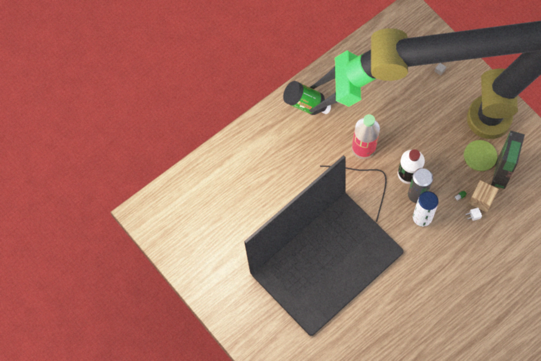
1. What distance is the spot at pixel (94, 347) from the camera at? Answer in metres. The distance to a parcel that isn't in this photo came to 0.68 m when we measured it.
About 4.13 m
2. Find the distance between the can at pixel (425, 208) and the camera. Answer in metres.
About 3.22 m
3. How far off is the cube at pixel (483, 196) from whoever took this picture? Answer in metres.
About 3.32 m
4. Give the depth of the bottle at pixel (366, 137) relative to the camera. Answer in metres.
About 3.29 m
